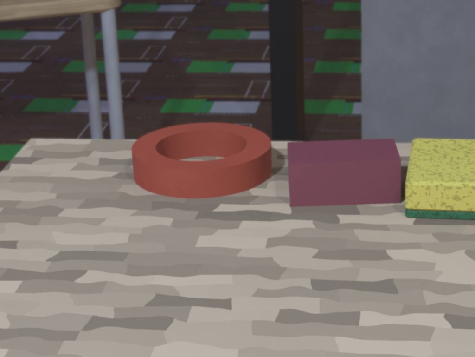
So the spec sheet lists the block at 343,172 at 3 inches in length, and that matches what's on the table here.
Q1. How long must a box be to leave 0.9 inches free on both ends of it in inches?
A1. 4.8 inches.

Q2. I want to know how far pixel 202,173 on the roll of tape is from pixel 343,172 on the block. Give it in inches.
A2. 3.9 inches.

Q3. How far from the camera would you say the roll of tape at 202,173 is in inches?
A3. 33.5 inches.

